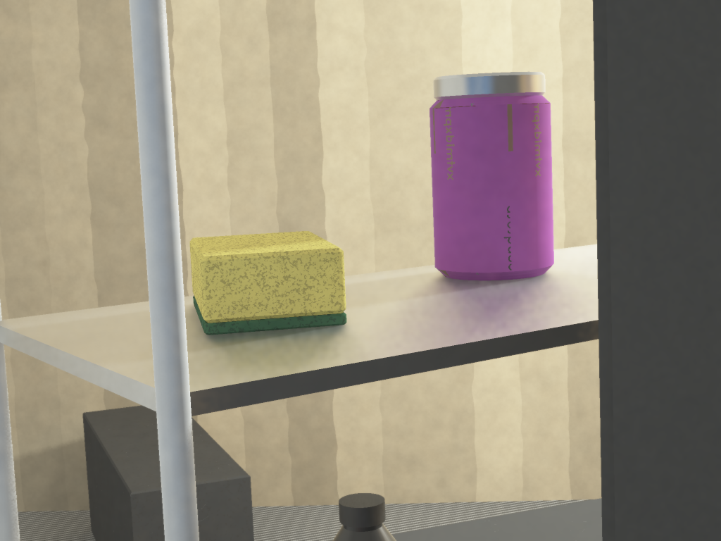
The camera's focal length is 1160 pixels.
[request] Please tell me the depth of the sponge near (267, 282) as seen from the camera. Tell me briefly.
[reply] The depth of the sponge near (267, 282) is 58.8 centimeters.
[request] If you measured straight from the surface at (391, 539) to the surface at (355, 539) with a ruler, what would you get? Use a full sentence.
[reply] The distance from the surface at (391, 539) to the surface at (355, 539) is 2.5 centimeters.
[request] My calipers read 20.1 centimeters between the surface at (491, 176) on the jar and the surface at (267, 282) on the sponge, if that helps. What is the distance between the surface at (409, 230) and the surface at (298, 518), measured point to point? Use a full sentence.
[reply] The segment joining the surface at (409, 230) and the surface at (298, 518) has a length of 91.9 centimeters.
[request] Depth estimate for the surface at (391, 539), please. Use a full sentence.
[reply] In camera coordinates, the surface at (391, 539) has a depth of 74.7 centimeters.
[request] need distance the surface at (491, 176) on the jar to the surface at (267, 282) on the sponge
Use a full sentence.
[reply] Measured point to point, the surface at (491, 176) on the jar and the surface at (267, 282) on the sponge are 20.1 centimeters apart.
